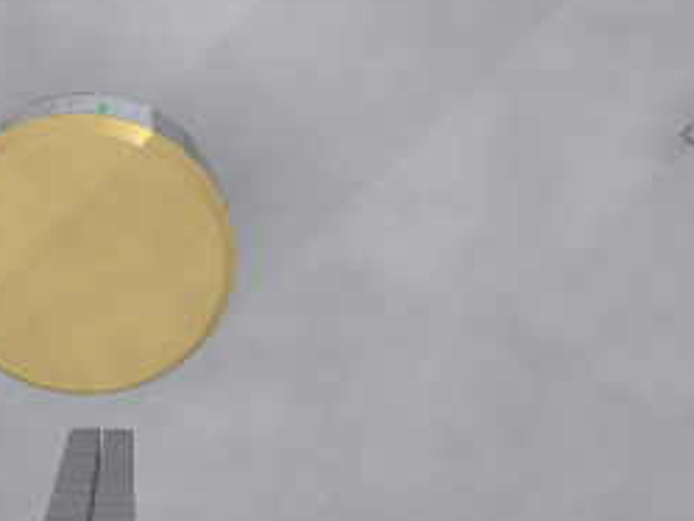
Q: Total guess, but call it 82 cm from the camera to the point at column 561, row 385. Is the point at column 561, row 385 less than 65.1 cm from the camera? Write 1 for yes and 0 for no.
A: 1
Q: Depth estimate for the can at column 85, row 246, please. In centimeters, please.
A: 17.5 cm
